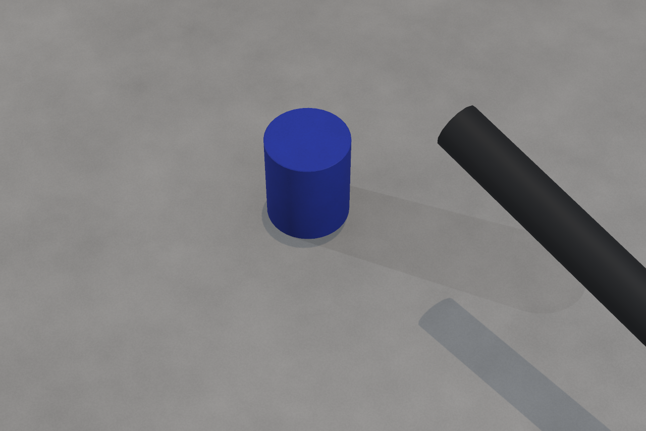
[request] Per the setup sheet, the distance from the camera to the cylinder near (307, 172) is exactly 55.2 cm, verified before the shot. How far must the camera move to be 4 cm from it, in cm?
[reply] 51.2 cm.
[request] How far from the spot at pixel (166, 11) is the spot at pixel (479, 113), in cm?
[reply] 29 cm.
